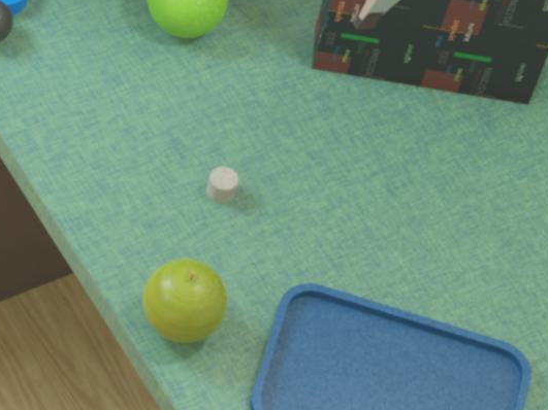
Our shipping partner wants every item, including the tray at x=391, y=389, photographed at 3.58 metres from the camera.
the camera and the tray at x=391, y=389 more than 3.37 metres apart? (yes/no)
No
